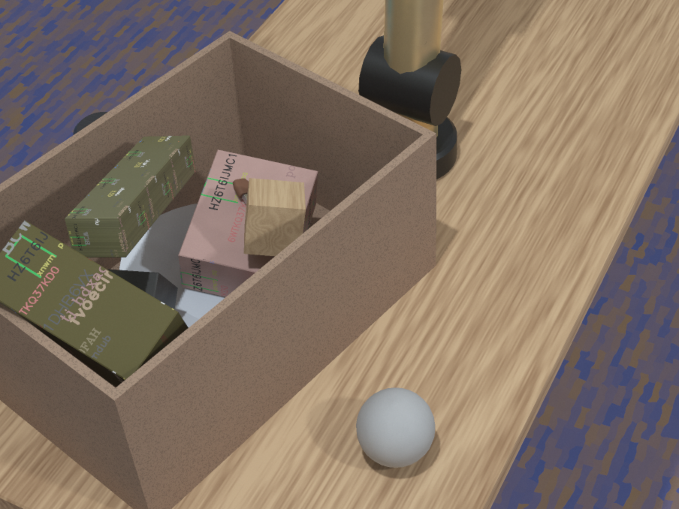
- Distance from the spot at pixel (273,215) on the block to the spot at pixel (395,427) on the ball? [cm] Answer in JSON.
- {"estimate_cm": 21.5}
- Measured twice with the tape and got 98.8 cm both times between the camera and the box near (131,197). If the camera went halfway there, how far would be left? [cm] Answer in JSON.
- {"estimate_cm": 49.4}
